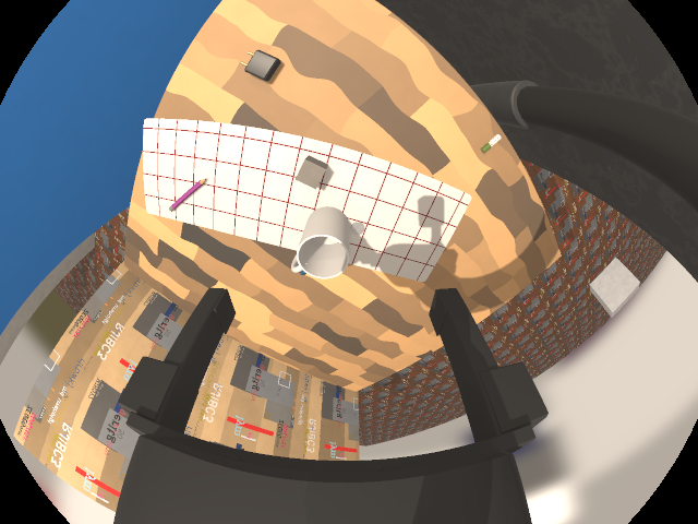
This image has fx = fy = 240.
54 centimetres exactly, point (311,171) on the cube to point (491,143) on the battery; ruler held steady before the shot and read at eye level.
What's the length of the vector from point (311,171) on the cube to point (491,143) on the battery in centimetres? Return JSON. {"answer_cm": 54}
